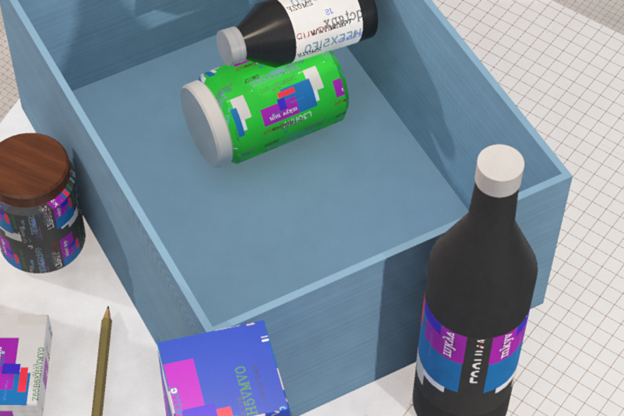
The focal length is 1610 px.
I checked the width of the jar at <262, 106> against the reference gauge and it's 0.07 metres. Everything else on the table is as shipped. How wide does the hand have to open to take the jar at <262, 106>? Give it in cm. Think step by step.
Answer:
Real size = 7.0 cm, as given
So the width is 7.0 cm.
